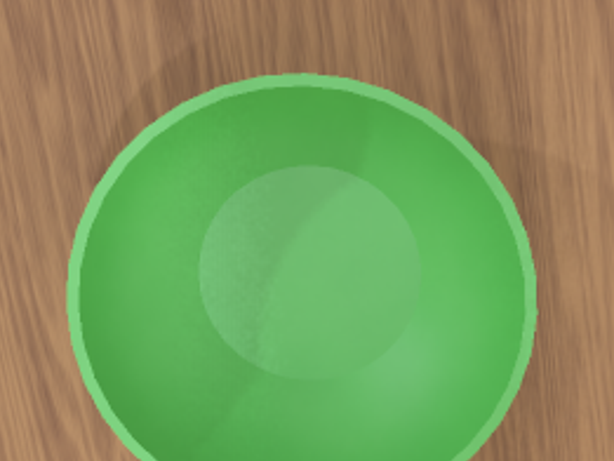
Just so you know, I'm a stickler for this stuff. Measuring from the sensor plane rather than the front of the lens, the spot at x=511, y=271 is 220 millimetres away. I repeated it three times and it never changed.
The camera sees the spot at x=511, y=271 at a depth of 220 millimetres.
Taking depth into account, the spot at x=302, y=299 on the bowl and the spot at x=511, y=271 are 51 millimetres apart.
